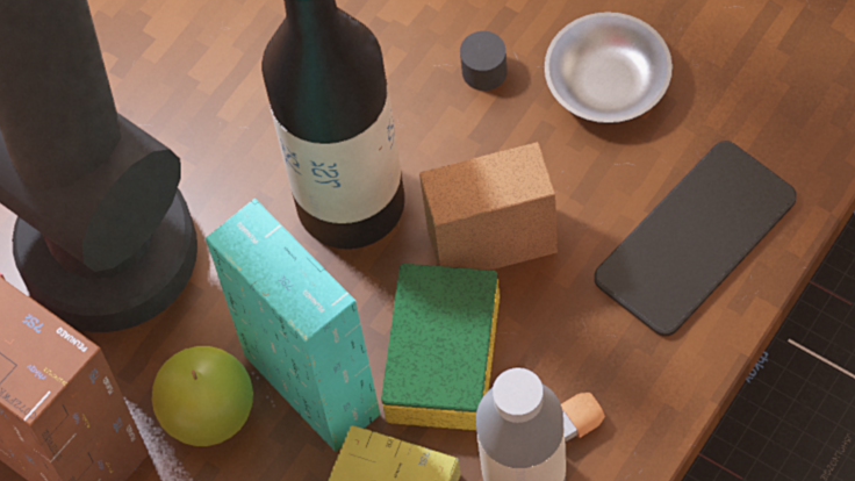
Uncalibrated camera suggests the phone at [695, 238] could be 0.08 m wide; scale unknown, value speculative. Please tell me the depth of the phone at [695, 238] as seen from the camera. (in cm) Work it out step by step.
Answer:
Physical span ≈ 7.1 cm
Opposite edges: (659, 203), (732, 271)
Apparent span = √((732 − 659)² + (271 − 203)²) = 100 px
Focal length ≈ 2340 px
Distance = focal length × physical span ÷ apparent span = 2340 × 7.1 ÷ 100 = 166.1 cm
